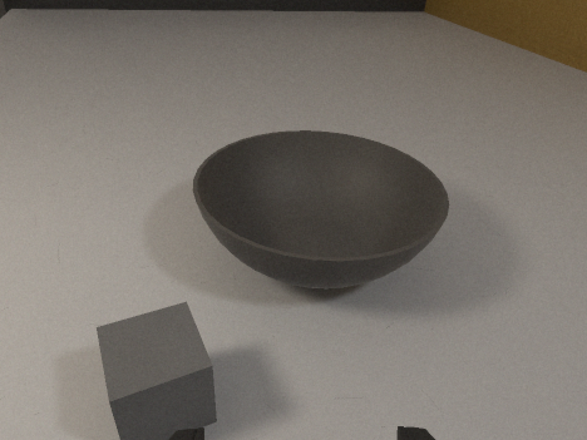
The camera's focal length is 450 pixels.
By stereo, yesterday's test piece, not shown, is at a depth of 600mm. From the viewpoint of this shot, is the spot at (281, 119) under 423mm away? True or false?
false
